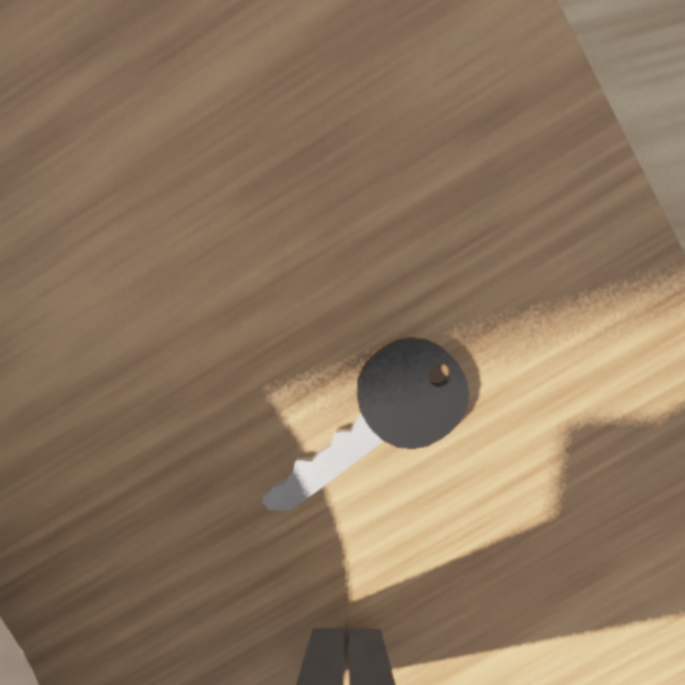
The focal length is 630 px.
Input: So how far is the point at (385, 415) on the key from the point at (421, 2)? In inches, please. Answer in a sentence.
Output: Measured point to point, the point at (385, 415) on the key and the point at (421, 2) are 2.7 inches apart.
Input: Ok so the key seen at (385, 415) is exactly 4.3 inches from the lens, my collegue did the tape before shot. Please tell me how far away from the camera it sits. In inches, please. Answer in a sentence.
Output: The z-distance from the camera to the key seen at (385, 415) is 4.3 inches.
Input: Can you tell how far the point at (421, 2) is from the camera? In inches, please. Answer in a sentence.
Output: The z-distance from the camera to the point at (421, 2) is 4 inches.
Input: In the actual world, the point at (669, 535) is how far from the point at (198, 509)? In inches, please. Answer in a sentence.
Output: A straight line from the point at (669, 535) to the point at (198, 509) would be 3.5 inches long.
